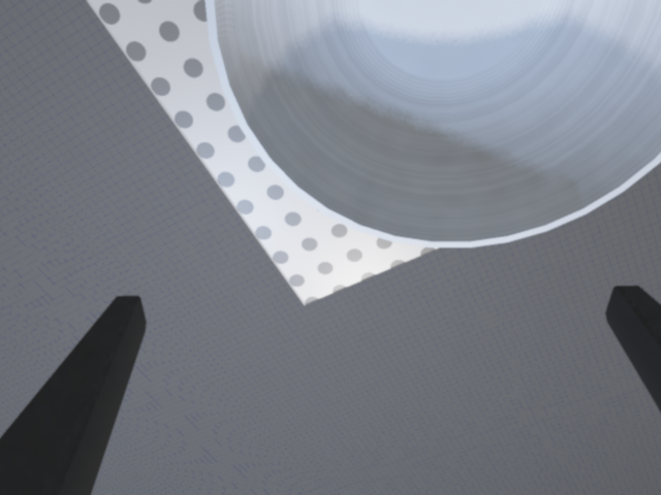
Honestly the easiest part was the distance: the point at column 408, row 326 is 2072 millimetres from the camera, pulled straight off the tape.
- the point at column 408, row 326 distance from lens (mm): 2072
